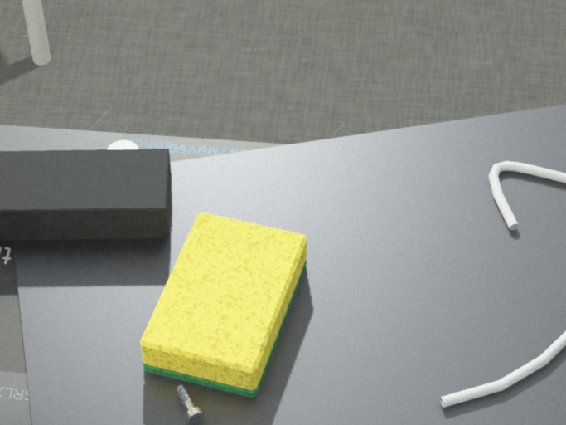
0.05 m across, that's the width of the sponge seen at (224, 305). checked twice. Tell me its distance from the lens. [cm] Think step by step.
Actual span = 5.0 cm (your figure)
Edges: (167, 281), (283, 325)
Span in the image = sqrt((283 - 167)**2 + (325 - 281)**2) = 124 px
Focal length ~ 1450 px
Distance = focal length * actual span / span in the image = 1450 * 5.0 / 124 = 58.5 cm
